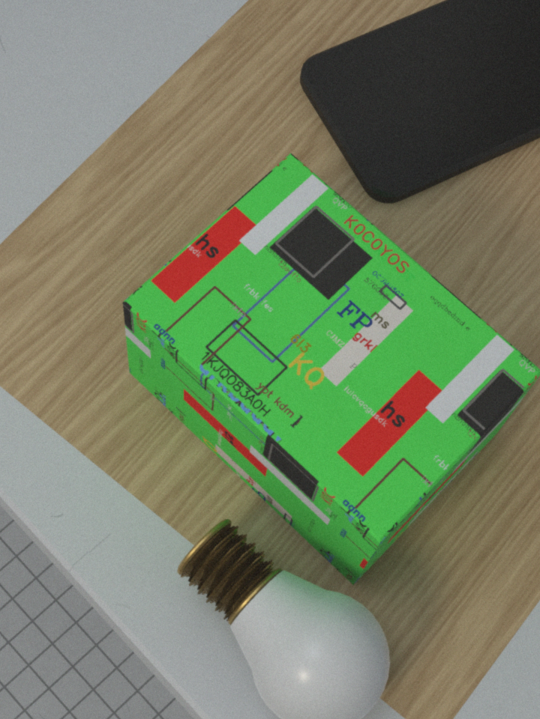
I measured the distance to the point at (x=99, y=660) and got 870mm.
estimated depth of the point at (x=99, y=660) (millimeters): 870
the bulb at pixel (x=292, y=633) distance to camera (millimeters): 321
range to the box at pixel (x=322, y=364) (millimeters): 327
